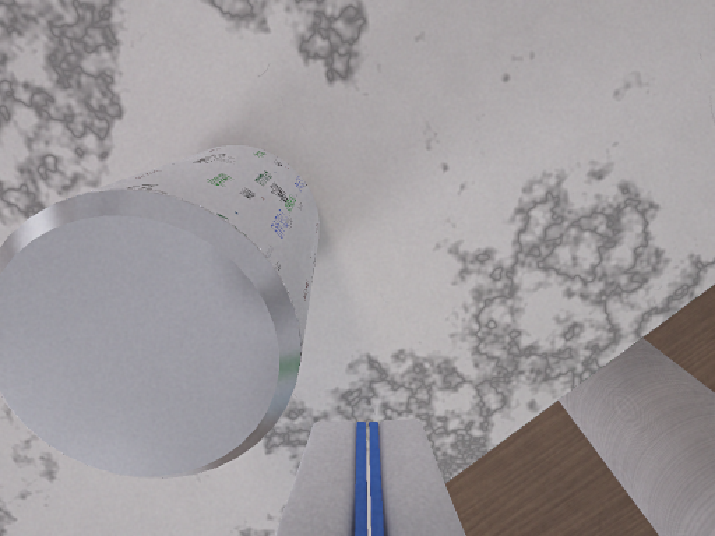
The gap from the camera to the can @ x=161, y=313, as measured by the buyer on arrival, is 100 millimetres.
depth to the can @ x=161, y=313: 100 millimetres.
